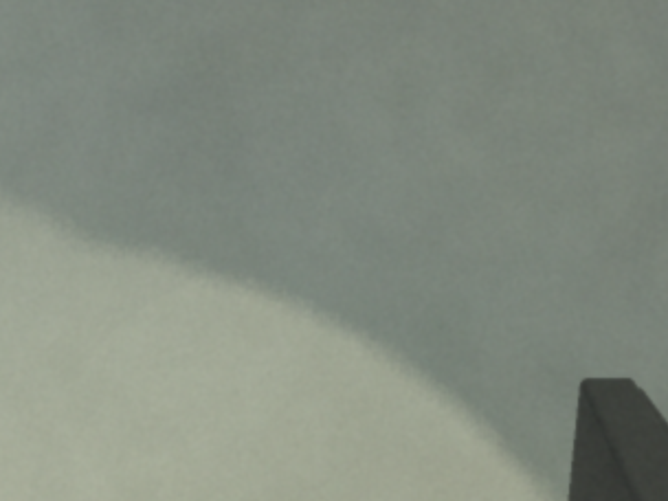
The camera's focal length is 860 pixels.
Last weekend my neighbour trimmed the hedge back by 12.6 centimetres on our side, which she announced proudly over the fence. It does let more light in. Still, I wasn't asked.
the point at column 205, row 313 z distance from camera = 13.6 centimetres
